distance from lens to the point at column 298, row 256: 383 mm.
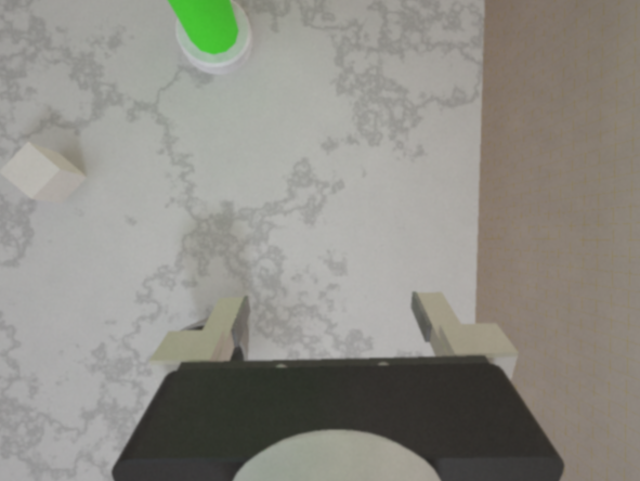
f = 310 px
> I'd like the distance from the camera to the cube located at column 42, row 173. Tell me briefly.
320 mm from the camera.
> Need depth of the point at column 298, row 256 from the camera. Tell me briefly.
No need to estimate: it's 383 mm.
